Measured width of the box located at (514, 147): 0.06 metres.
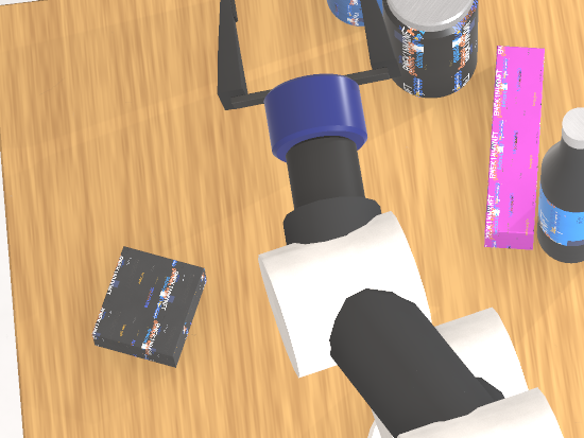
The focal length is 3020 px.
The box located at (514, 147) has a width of 0.06 metres.
